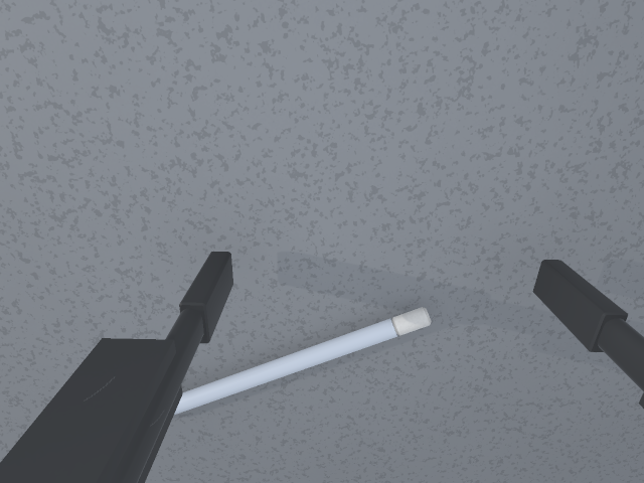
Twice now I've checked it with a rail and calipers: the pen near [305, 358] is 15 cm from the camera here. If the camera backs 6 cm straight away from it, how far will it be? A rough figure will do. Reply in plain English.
It works out to 21 cm.

